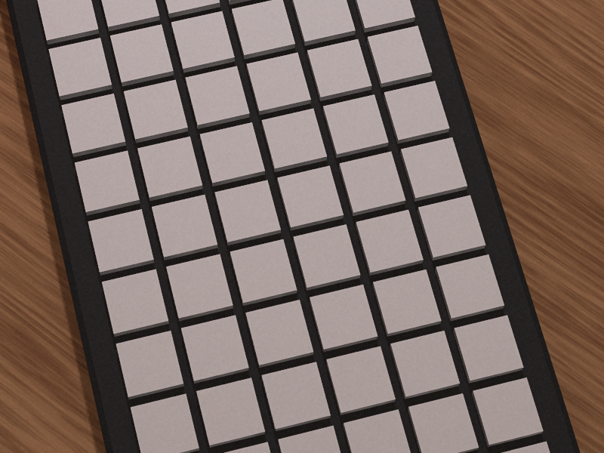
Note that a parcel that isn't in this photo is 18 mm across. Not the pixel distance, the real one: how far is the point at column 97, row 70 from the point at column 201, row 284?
roughly 75 mm

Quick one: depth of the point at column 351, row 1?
roughly 509 mm

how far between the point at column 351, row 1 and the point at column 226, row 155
roughly 65 mm

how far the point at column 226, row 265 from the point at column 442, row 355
roughly 68 mm

